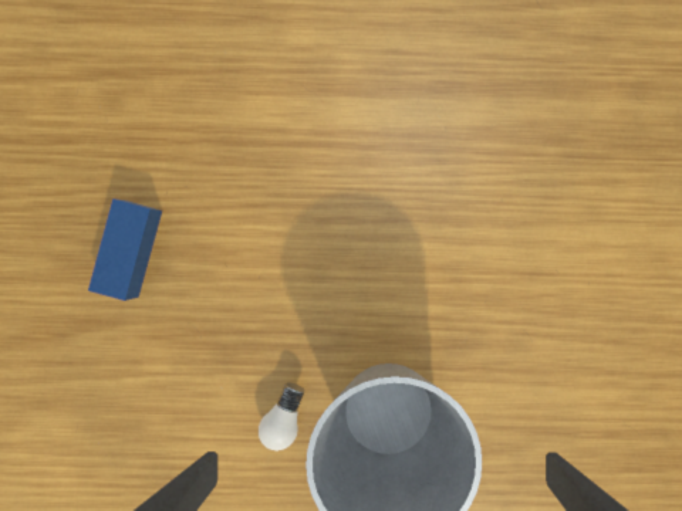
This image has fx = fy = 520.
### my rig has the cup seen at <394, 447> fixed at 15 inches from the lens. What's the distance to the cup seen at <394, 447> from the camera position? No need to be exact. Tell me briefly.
The stated value is 15 inches.

